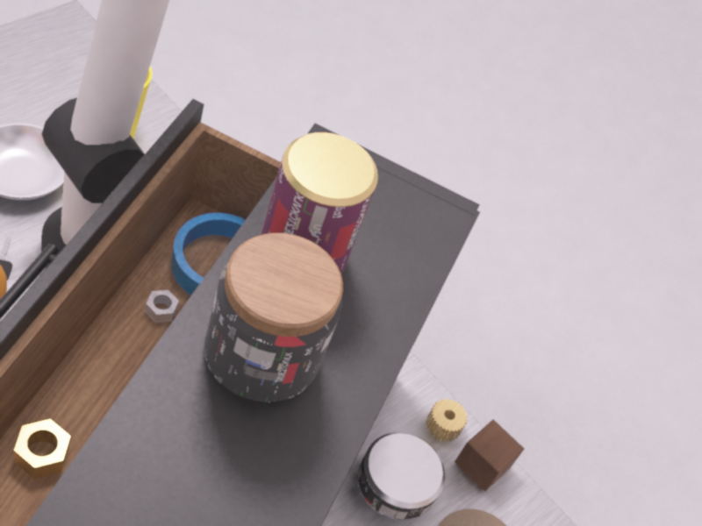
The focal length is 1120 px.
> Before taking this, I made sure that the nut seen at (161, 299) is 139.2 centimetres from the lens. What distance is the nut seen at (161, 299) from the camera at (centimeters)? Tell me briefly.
139.2 cm.
